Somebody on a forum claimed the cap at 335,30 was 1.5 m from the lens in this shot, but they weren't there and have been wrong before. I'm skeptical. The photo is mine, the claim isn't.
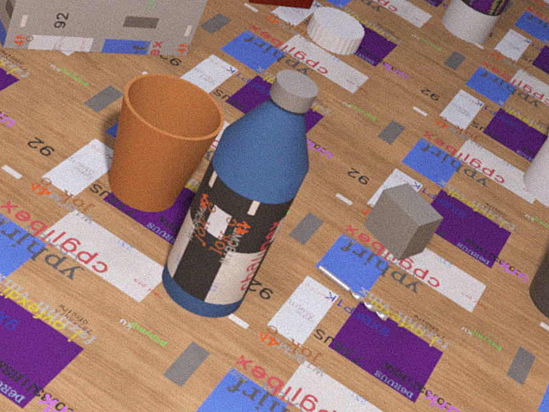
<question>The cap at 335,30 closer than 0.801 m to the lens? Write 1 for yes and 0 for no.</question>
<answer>0</answer>
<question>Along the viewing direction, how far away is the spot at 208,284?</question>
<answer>0.85 m</answer>
